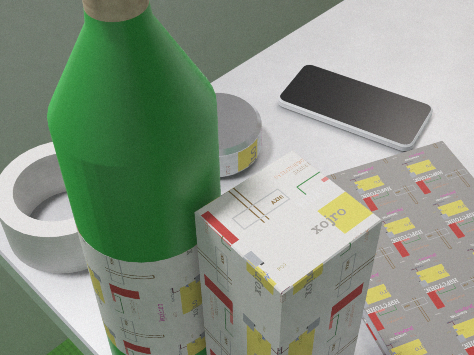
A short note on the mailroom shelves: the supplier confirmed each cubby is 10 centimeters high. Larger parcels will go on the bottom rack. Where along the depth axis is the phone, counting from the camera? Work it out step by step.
Real size ≈ 14.2 cm
Opposite edges: (290, 81), (422, 130)
Apparent size = √((422 - 290)² + (130 - 81)²) = 141 px
Focal length ≈ 720 px
Distance from the camera = focal length · real size / apparent size = 720 · 14.2 / 141 = 72.5 cm
